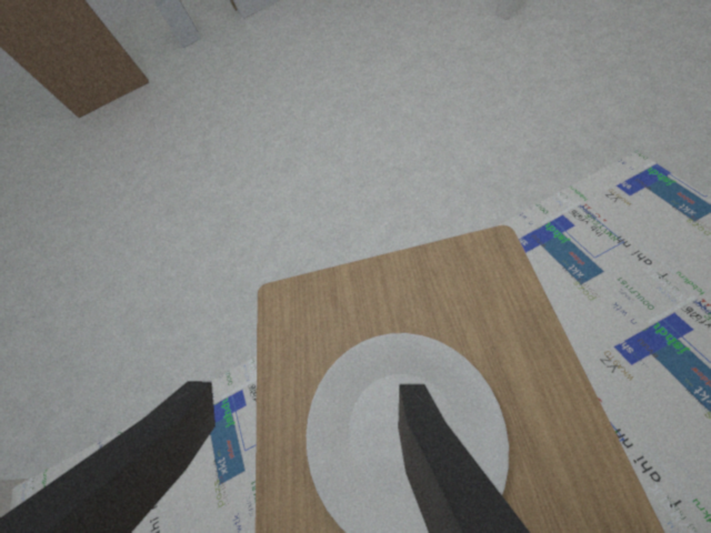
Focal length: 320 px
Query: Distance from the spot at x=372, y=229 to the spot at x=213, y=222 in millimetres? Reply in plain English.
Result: ~793 mm
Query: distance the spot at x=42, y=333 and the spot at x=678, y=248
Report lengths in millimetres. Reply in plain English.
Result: 2142 mm or so.
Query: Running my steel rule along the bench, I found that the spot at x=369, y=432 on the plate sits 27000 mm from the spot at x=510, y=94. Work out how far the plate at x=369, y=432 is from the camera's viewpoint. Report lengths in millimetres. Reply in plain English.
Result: 386 mm from the camera.
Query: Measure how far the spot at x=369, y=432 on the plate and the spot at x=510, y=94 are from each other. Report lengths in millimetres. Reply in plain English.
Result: About 1688 mm, going by the photo. Is 27000 mm a typo?
